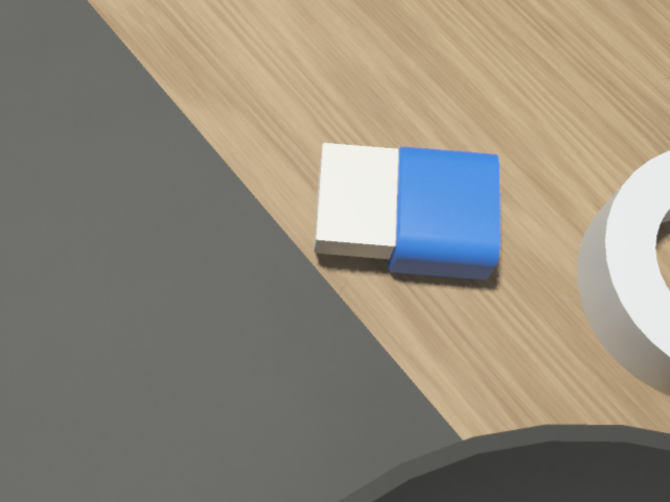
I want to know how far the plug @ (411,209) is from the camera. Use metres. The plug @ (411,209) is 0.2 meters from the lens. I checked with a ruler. 0.2 meters
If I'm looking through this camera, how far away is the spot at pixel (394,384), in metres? 0.205 meters
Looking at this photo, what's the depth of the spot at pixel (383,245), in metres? 0.199 meters
